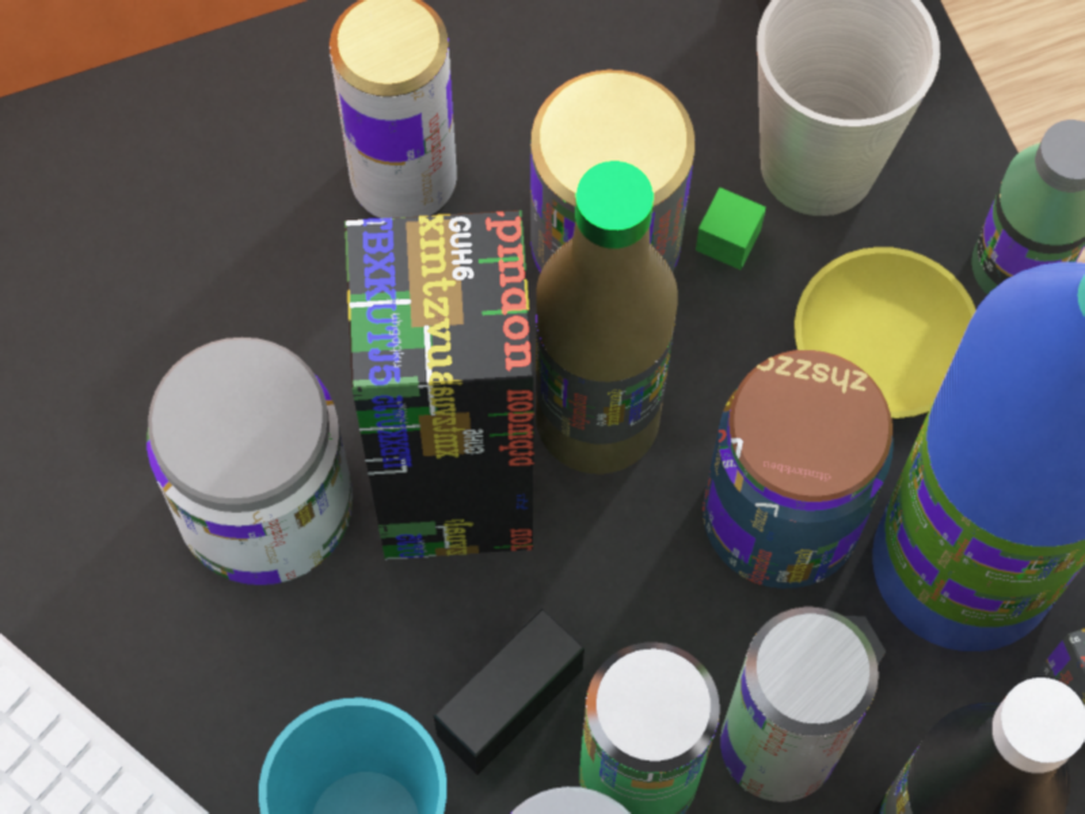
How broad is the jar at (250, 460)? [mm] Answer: 80 millimeters
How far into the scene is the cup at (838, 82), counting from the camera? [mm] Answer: 1105 millimeters
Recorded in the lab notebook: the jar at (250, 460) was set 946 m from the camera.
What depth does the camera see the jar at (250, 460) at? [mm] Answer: 946 m can't be right. It looks like about 946 millimeters.
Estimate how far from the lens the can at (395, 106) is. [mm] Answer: 999 millimeters
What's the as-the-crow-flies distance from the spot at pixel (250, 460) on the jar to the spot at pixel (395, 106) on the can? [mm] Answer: 176 millimeters
